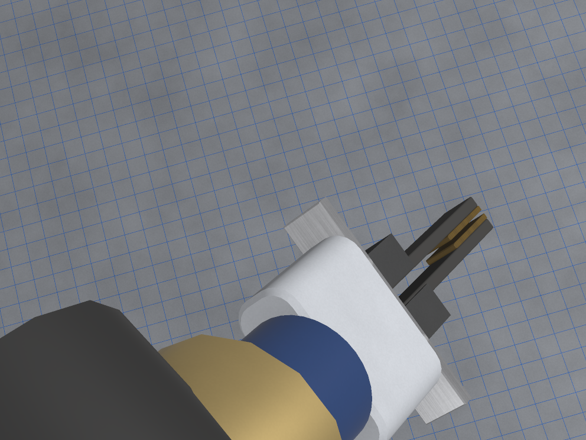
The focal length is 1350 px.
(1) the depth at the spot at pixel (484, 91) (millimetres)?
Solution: 987
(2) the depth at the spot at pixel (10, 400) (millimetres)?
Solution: 328
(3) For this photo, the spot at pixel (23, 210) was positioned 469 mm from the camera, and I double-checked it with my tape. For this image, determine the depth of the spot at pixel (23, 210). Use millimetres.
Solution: 469
